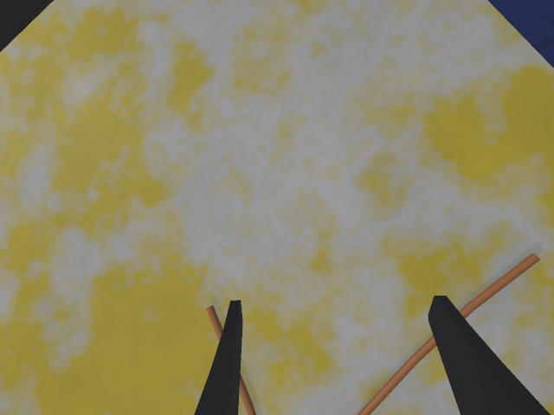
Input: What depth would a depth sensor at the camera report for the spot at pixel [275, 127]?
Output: 21.9 centimetres.
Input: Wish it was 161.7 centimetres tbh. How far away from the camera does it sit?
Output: 21.9 centimetres.
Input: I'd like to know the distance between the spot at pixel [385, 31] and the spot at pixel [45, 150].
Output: 23 centimetres.
